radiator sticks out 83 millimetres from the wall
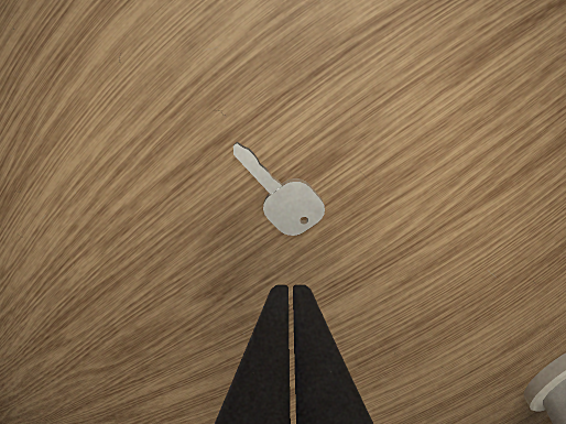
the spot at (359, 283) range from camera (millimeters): 190
